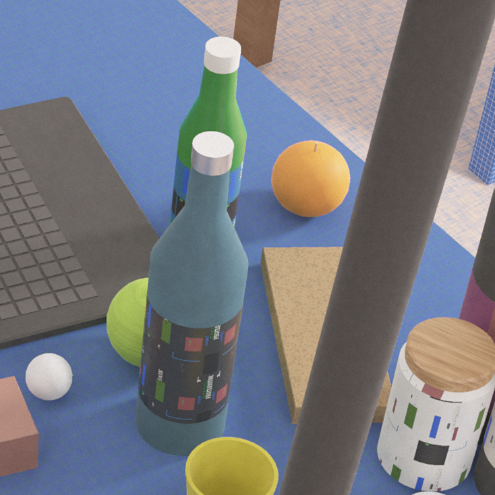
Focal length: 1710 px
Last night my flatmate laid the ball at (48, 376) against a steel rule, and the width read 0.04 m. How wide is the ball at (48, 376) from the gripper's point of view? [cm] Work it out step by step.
Physical span ≈ 4.0 cm (given)
Answer: 4.0 cm
